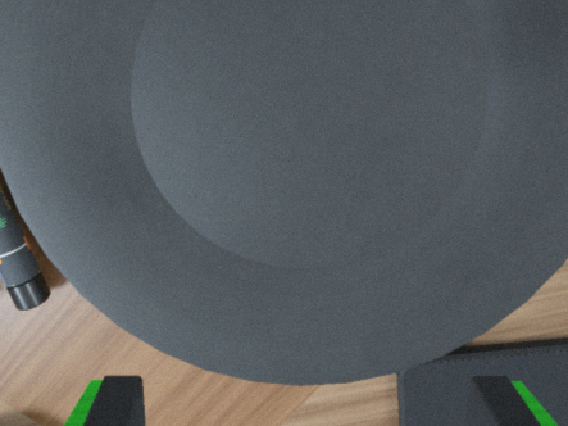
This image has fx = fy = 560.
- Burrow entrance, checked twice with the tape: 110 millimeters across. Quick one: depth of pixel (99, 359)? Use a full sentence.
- Along the camera's viewing axis, pixel (99, 359) is 252 millimeters out.
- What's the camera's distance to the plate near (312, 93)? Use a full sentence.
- The depth of the plate near (312, 93) is 208 millimeters.
